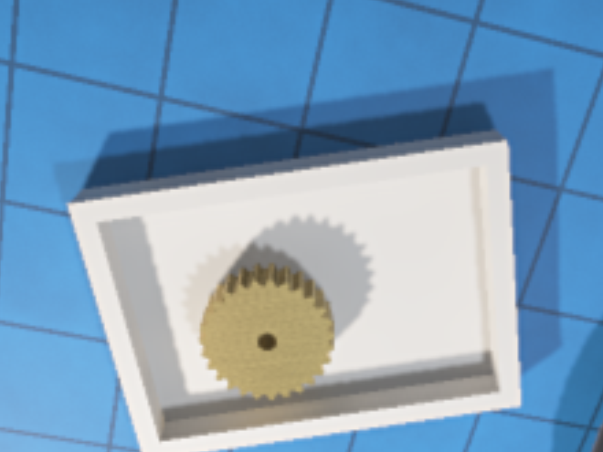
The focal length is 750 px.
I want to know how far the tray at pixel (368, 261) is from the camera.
Approximately 289 millimetres
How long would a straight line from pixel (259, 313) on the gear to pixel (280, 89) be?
Approximately 82 millimetres
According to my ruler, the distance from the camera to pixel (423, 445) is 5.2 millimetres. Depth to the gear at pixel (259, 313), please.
Approximately 278 millimetres
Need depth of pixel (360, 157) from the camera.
Approximately 266 millimetres
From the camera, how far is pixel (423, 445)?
That 5.2 millimetres doesn't fit this picture. I'd estimate 322 millimetres.
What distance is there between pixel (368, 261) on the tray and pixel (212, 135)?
Approximately 76 millimetres
